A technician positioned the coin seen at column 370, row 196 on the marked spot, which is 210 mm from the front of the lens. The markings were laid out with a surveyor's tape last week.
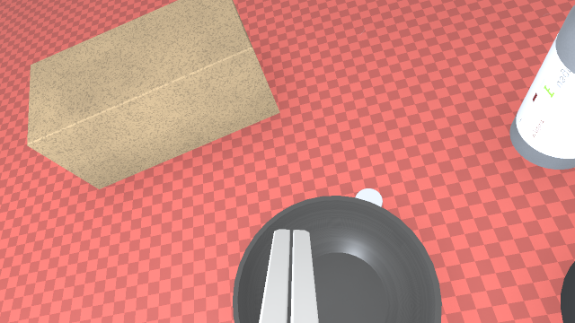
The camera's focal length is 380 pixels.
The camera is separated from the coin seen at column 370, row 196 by 210 mm.
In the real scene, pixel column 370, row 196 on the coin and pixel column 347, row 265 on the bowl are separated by 40 mm, point to point.
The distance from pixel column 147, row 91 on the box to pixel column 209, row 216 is 80 mm.
